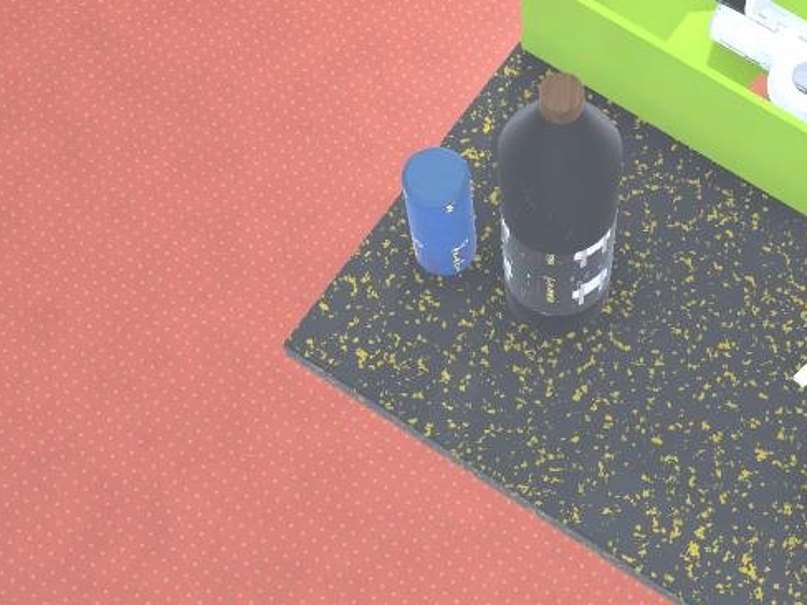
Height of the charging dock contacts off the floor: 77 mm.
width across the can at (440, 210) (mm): 52
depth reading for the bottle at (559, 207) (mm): 1033
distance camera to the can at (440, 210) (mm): 1151
